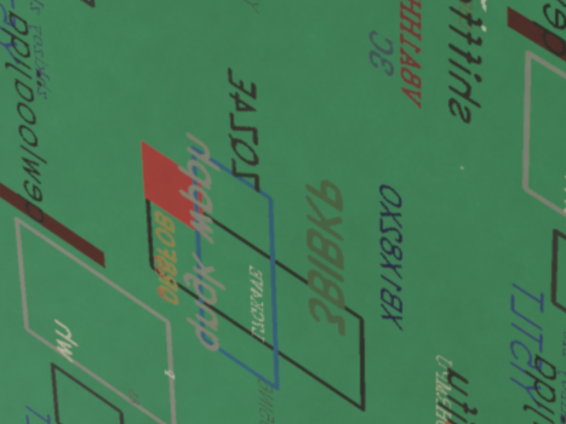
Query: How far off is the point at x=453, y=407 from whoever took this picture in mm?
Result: About 627 millimeters
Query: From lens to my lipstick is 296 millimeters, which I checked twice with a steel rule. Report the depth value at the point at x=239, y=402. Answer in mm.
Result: About 668 millimeters
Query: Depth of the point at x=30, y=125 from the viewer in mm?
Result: About 665 millimeters
